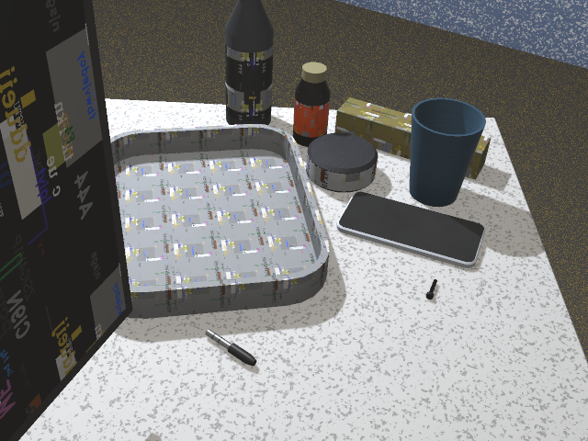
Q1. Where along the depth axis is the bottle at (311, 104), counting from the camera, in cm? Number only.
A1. 90.1

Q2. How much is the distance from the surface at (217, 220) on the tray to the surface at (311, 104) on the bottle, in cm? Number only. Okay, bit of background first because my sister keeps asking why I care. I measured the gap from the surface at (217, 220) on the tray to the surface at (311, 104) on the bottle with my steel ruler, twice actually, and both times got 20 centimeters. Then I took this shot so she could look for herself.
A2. 20

